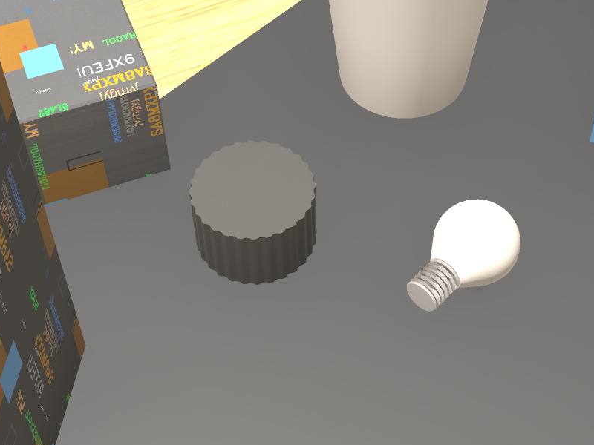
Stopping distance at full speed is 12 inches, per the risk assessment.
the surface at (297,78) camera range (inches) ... 18
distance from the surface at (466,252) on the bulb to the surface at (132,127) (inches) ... 5
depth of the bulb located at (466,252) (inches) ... 15
